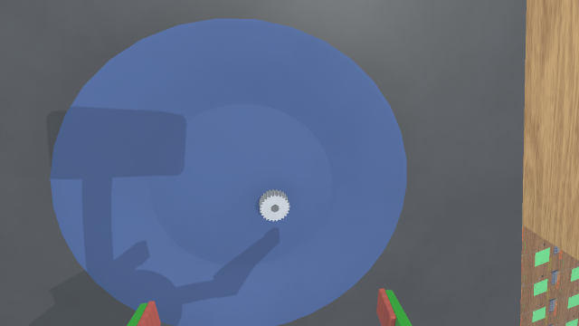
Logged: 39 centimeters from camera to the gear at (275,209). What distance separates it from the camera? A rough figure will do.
The distance from the camera to the gear at (275,209) is 39 centimeters.
